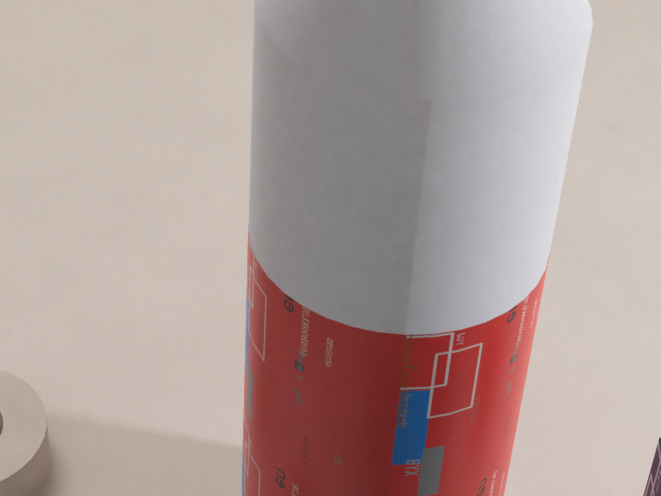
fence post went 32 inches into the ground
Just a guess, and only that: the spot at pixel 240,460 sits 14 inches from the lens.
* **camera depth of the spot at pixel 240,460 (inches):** 23.5
